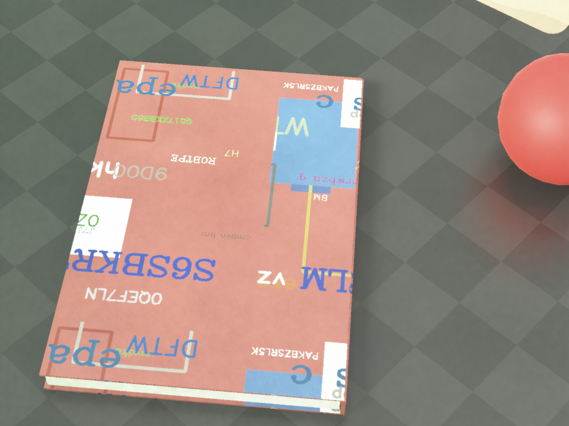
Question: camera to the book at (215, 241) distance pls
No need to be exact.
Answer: 52cm.

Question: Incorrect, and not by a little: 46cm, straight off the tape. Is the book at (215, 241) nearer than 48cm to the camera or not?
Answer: Yes.

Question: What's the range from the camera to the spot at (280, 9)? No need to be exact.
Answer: 57cm.

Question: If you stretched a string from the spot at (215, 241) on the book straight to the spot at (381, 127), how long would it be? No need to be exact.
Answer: 11cm.

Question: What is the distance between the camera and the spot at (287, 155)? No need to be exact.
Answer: 49cm.

